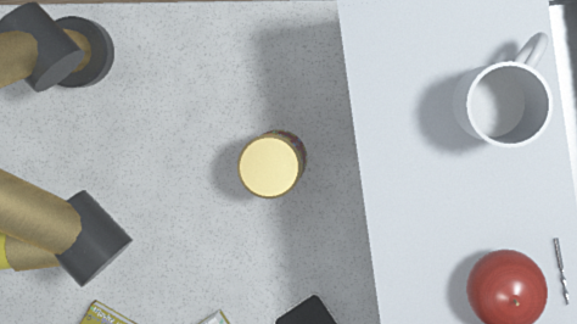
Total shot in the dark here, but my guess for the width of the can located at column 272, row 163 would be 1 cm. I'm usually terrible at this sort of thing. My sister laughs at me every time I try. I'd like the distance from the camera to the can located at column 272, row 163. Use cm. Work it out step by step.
Real size ≈ 7.7 cm
Endpoints: (237, 163), (306, 163)
Apparent size = 306 − 237 = 69 px
Focal length ≈ 730 px
Depth = focal length × real size / apparent size = 730 × 7.7 / 69 = 81.5 cm
